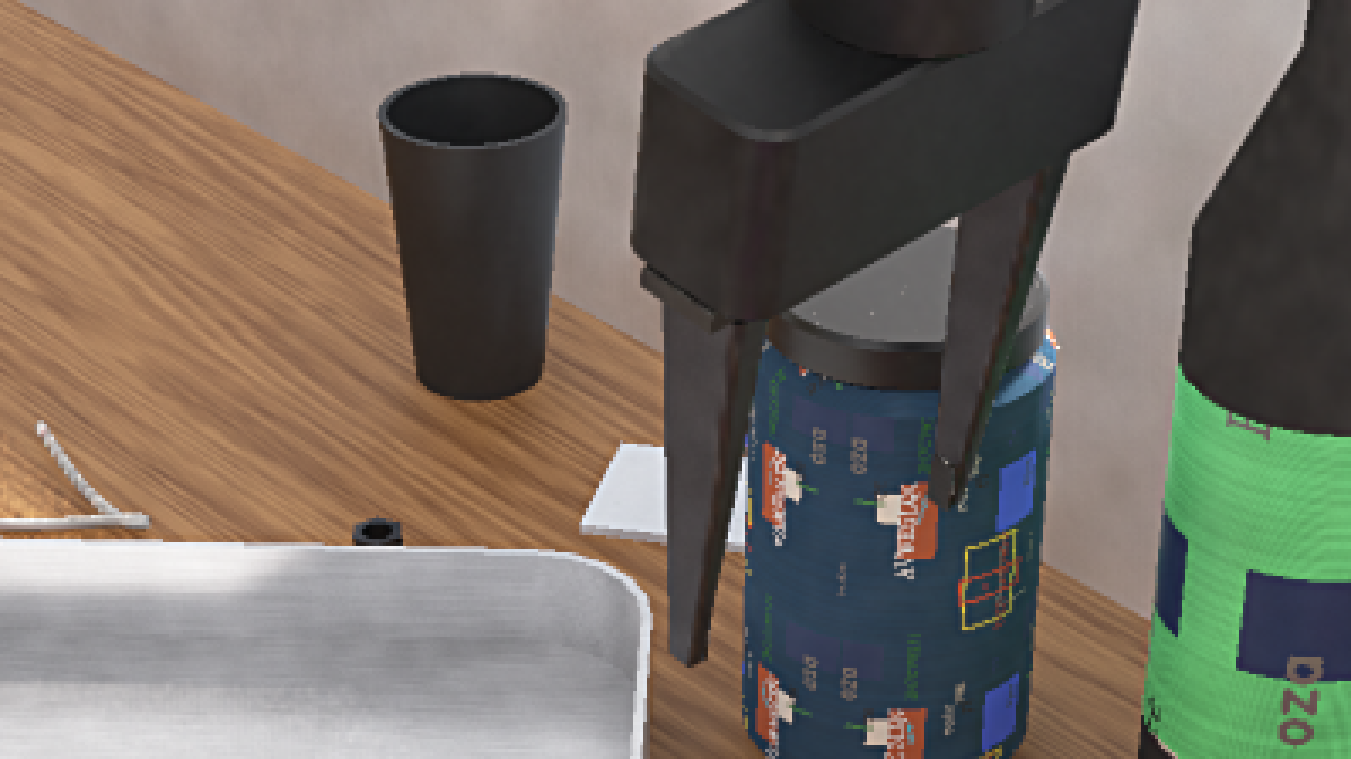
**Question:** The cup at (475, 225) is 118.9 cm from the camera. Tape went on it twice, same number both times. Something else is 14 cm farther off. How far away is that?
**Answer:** 132.9 cm.

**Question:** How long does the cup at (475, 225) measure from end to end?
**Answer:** 12.2 cm.

